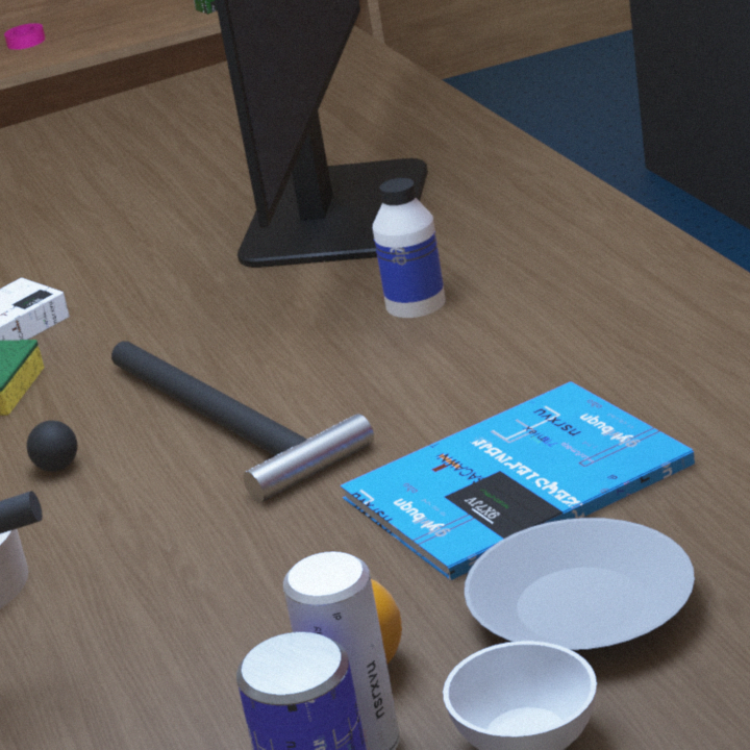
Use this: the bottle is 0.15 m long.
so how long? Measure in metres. 0.15 m
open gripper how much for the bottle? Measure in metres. 0.06 m
